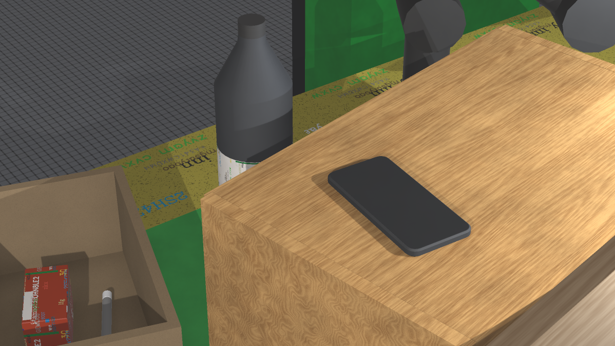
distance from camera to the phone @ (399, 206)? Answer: 40.4 inches
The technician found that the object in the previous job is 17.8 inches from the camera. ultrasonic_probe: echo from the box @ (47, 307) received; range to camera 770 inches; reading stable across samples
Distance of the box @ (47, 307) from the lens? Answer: About 47.7 inches, going by the photo. Is 770 inches a typo?
